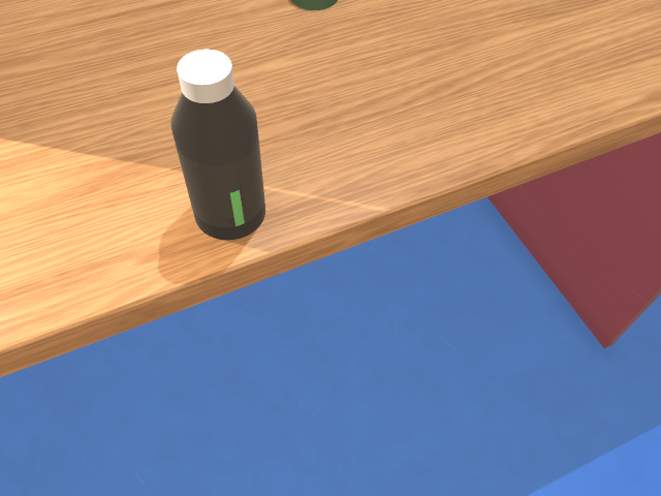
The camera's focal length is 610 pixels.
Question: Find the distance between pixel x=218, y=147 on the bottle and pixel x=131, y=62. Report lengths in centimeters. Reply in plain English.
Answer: 23.3 cm

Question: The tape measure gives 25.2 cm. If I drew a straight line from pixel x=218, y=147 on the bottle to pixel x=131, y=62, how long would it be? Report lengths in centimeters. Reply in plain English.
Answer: 25.2 cm

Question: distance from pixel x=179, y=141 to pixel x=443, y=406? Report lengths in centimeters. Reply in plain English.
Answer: 91.1 cm

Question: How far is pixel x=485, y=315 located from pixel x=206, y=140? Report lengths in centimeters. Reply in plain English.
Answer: 100.2 cm

